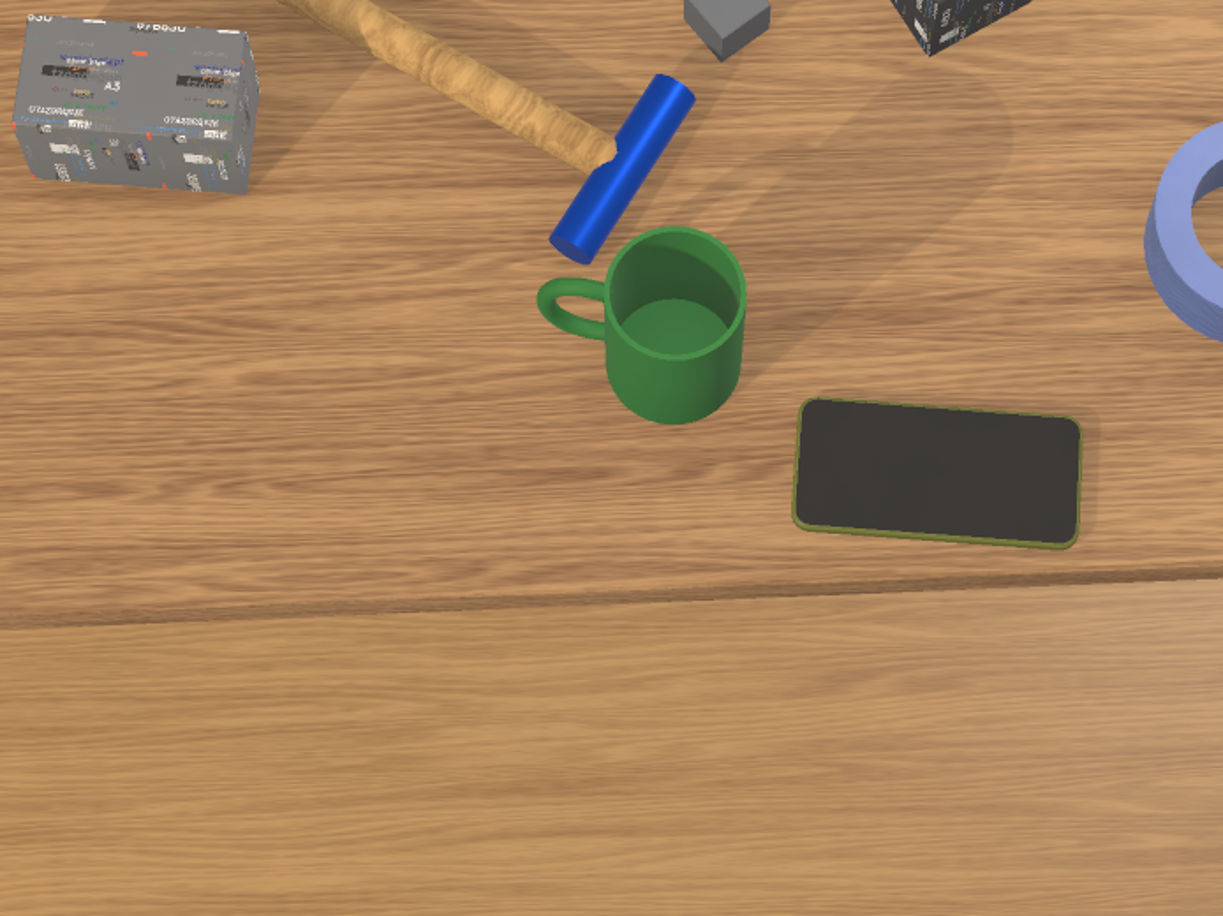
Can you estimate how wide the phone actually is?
Roughly 0.07 m.
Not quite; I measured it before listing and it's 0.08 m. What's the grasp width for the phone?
0.08 m.
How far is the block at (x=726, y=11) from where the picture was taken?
Roughly 2.3 m.
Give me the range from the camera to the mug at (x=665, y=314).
Roughly 2.27 m.
